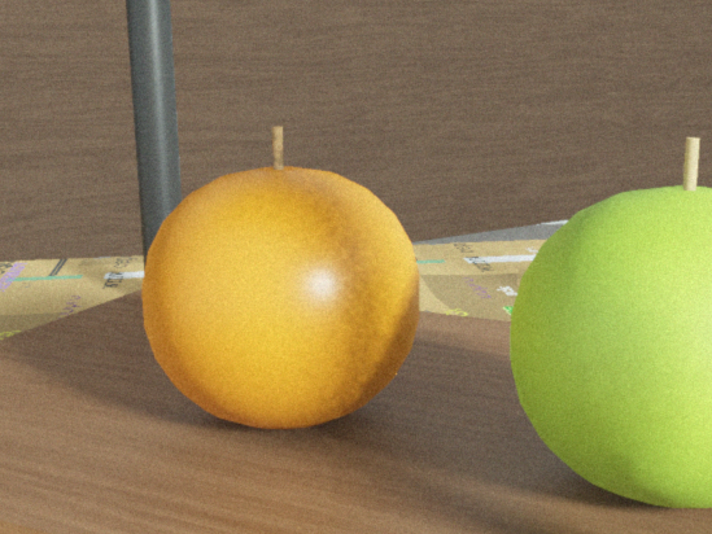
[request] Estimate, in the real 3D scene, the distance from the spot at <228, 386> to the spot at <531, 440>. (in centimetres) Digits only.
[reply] 7.3
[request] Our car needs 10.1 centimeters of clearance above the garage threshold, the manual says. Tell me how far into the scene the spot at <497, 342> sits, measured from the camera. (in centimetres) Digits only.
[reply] 31.1
